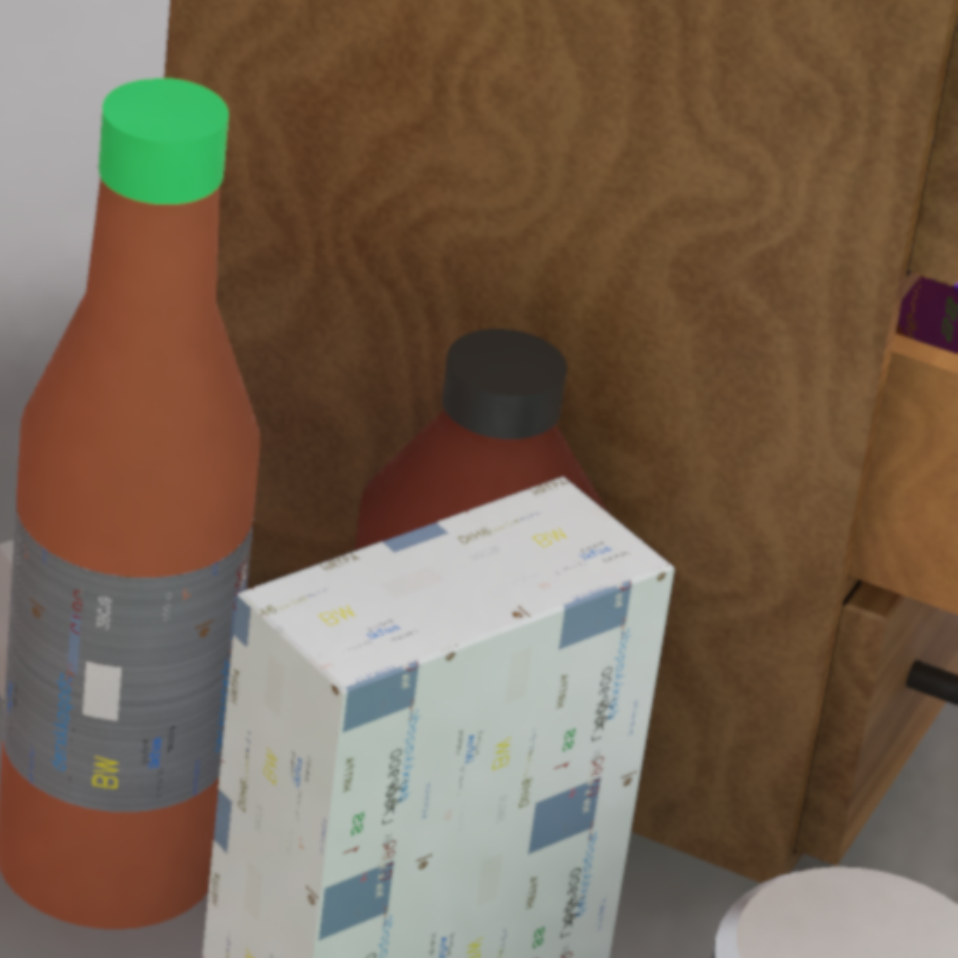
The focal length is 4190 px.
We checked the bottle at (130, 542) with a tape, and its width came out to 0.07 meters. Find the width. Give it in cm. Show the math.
Physical span = 7.0 cm (your figure)
No estimate is needed, so the answer is 7.0 cm.
